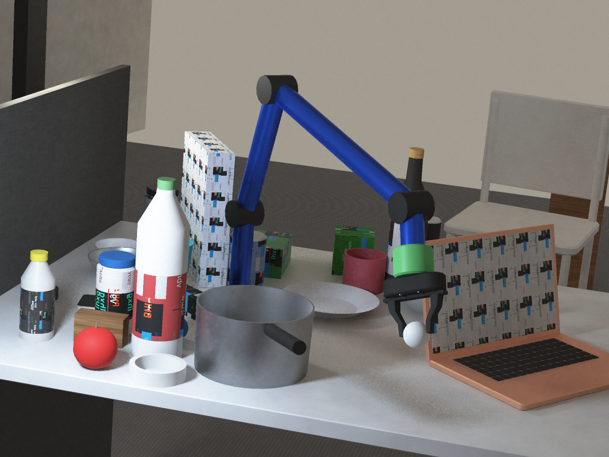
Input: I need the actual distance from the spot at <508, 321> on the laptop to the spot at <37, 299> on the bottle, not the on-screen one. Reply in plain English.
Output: 0.86 m or so.
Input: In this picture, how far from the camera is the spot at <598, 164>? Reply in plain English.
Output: I'd estimate 4.5 m.
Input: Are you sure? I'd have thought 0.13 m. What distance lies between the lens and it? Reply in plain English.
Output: It's about 4.5 m away.
